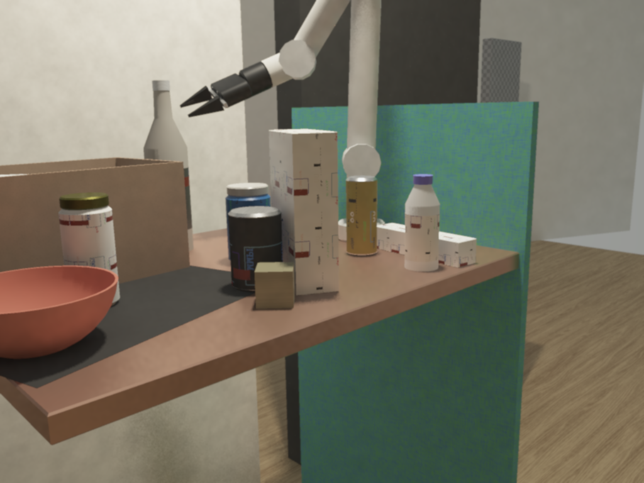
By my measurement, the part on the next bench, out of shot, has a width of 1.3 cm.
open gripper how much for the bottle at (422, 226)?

5.1 cm.

